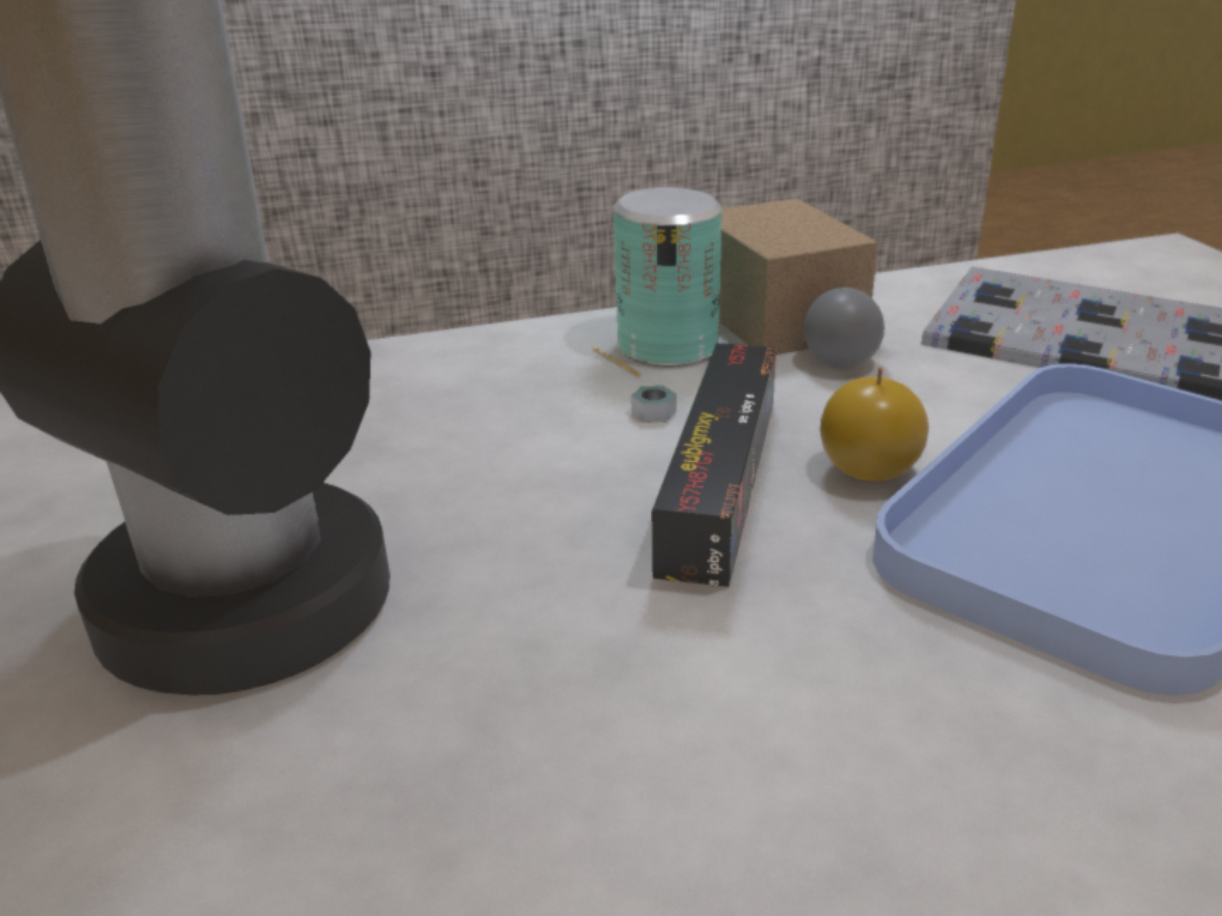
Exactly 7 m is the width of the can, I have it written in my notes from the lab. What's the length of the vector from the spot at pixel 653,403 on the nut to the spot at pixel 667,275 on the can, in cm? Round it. 10 cm
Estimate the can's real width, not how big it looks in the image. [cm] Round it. It looks closer to 7 cm, so I'd double-check that 7 m.
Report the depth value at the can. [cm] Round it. 72 cm
